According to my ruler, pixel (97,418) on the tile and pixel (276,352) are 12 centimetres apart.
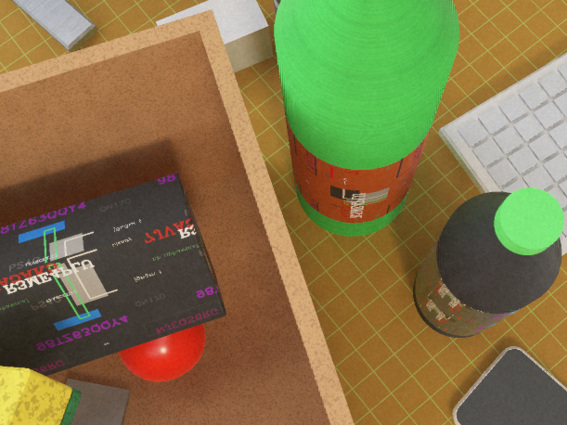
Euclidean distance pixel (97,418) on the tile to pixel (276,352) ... 12 centimetres
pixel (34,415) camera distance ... 34.4 centimetres
